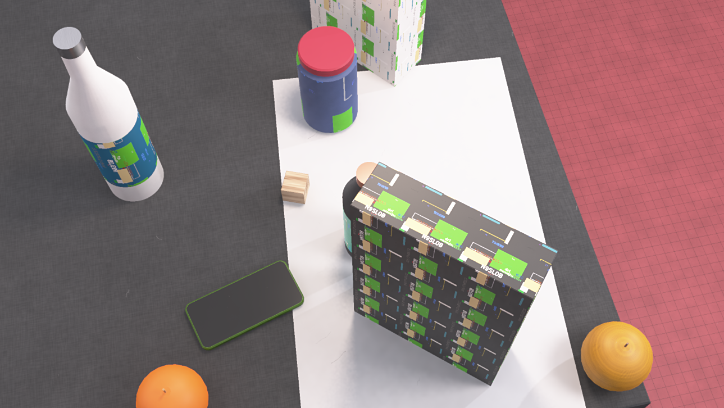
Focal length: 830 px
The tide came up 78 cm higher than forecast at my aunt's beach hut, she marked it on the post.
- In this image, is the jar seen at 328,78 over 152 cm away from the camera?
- No
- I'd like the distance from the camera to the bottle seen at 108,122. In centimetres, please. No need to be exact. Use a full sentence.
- Along the camera's viewing axis, the bottle seen at 108,122 is 97 cm out.
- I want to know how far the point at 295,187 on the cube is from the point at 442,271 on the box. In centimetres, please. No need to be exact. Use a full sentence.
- Taking depth into account, the point at 295,187 on the cube and the point at 442,271 on the box are 35 cm apart.
